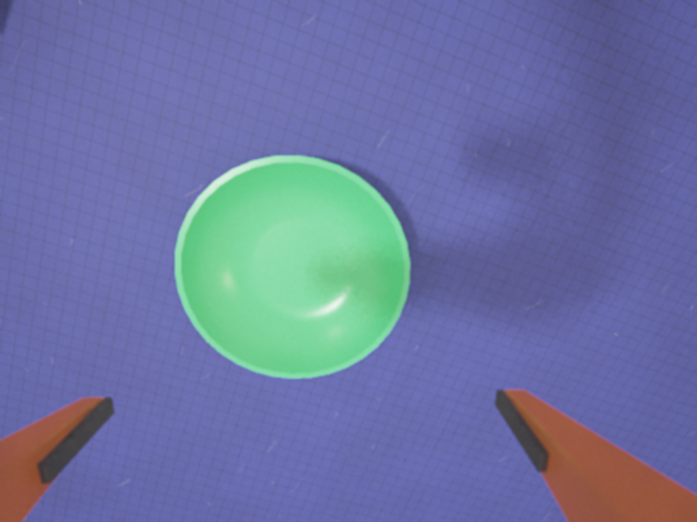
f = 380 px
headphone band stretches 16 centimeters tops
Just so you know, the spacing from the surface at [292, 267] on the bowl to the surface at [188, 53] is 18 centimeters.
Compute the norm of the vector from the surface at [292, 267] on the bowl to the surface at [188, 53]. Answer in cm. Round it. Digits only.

18

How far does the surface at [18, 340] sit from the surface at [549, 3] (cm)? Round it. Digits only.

52

